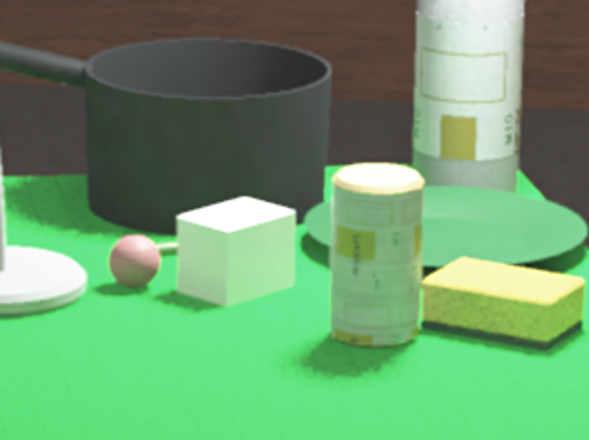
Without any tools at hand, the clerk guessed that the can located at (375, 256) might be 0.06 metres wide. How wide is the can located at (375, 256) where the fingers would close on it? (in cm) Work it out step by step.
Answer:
Depth ~ 254.8 cm
Edges: (332, 255), (421, 257)
Apparent size = sqrt((421 - 332)**2 + (257 - 255)**2) = 89 px
Focal length ~ 3540 px
Real size = depth * apparent size / focal length = 254.8 * 89 / 3540 = 6.4 cm
